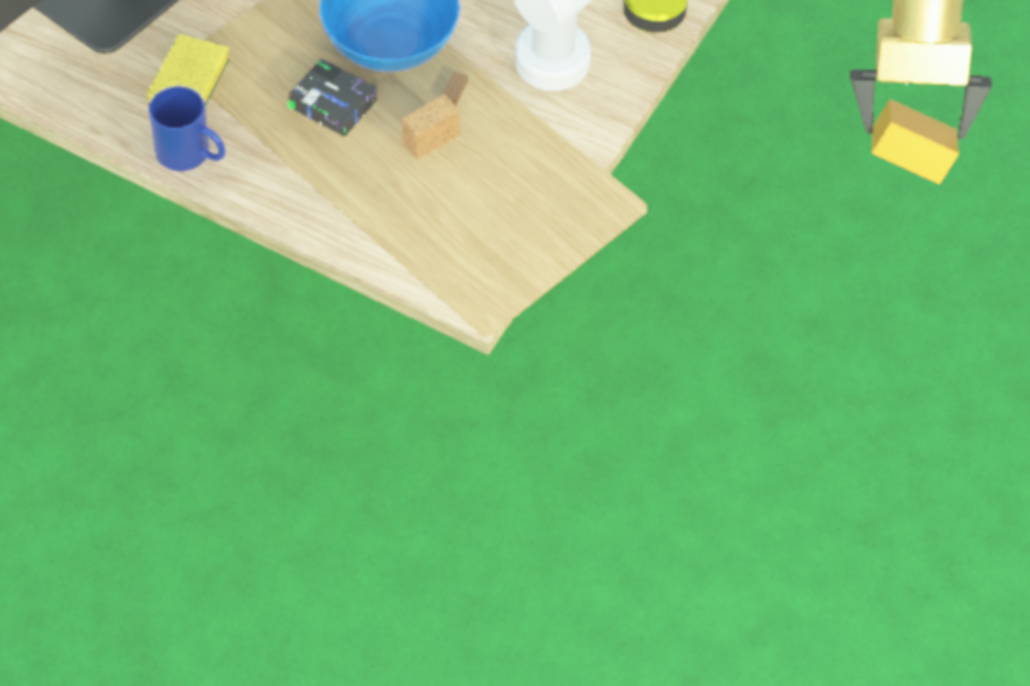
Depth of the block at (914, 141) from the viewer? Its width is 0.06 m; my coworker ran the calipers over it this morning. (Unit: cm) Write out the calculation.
True size ≈ 6.0 cm (given)
Edge pixels: (903, 167), (926, 117)
Size in the image = √((926 - 903)² + (167 - 117)²) = 55 px
Focal length ≈ 2520 px
Distance = focal length × true size / size in the image = 2520 × 6.0 / 55 = 274.9 cm
